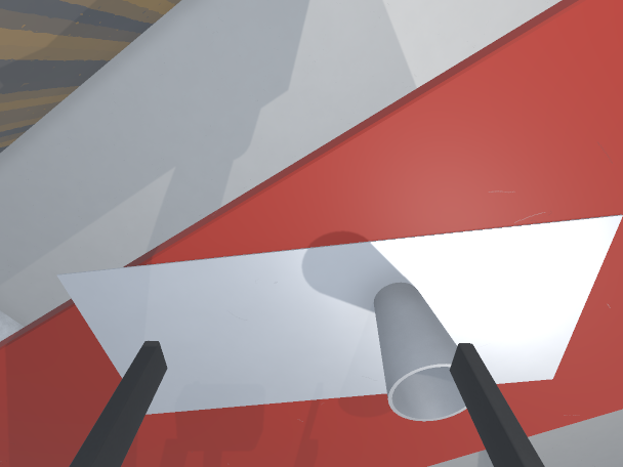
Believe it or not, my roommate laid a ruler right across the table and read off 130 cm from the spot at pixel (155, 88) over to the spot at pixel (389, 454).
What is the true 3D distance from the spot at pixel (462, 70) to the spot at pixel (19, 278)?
202 cm
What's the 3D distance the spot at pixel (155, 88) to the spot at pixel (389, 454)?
130 cm
